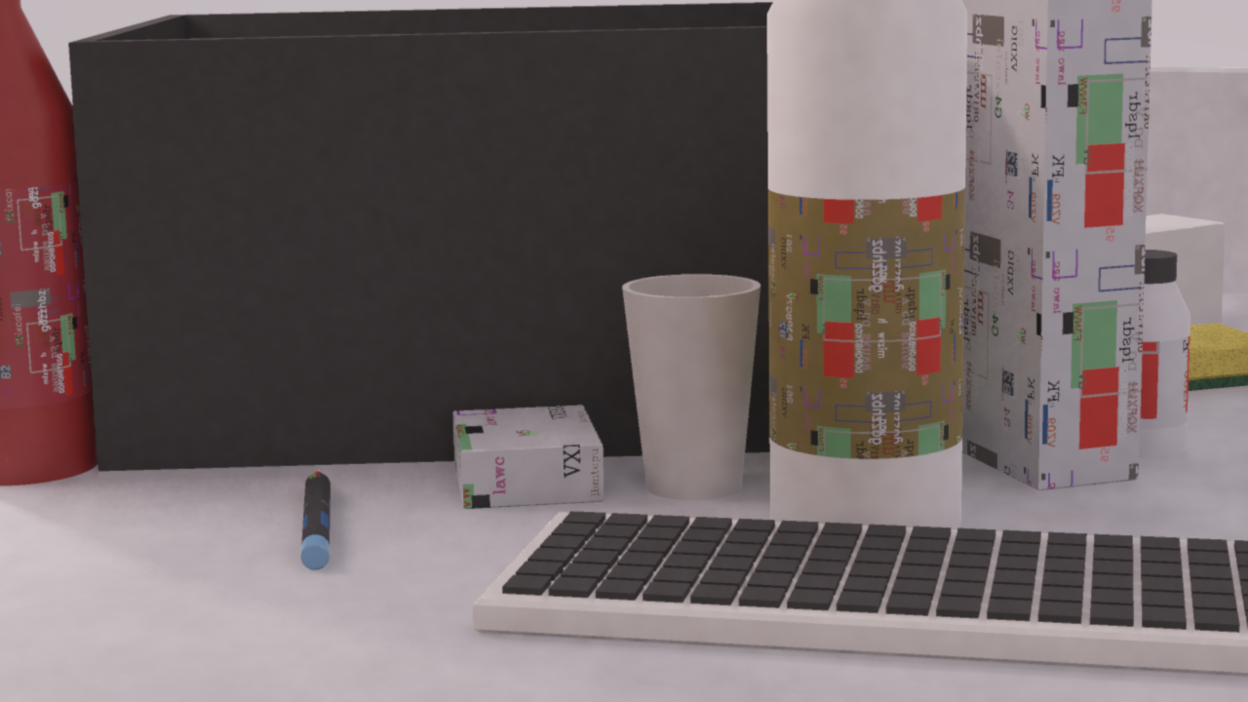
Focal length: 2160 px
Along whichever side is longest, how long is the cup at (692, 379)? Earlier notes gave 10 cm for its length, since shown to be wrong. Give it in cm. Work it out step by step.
Distance ≈ 105.5 cm
Opposite edges: (691, 274), (691, 499)
Span in the image = 499 − 274 = 225 px
Actual span = distance × span in the image ÷ focal length = 105.5 × 225 ÷ 2160 = 11.0 cm
